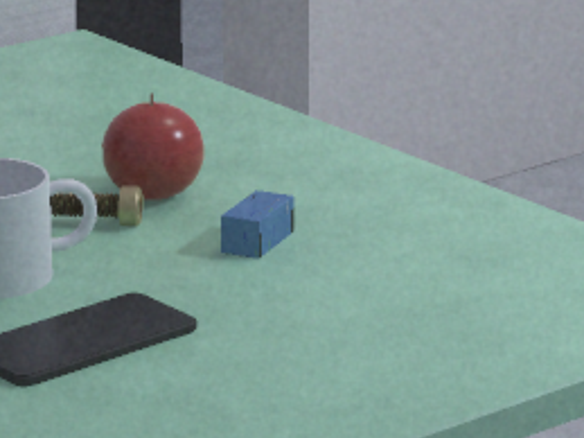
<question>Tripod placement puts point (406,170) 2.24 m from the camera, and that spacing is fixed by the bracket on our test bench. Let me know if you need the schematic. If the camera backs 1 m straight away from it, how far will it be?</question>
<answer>It works out to 3.24 m.</answer>
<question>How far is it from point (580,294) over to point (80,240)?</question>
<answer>It comes to 0.37 m.</answer>
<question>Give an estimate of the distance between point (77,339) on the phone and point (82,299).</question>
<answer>It comes to 0.09 m.</answer>
